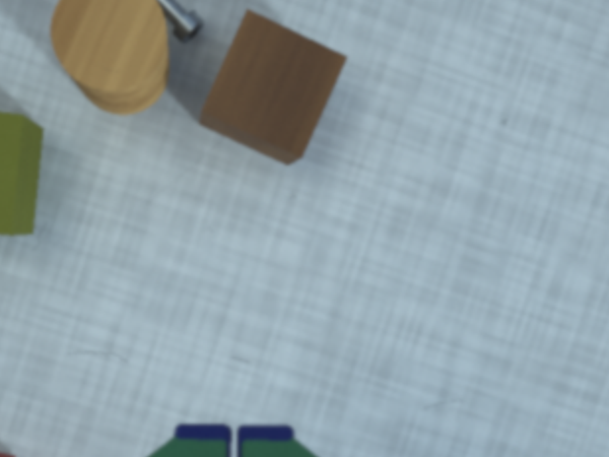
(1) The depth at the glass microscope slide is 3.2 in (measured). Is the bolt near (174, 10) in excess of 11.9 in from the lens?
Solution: no
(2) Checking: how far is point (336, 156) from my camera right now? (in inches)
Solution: 9.8 in
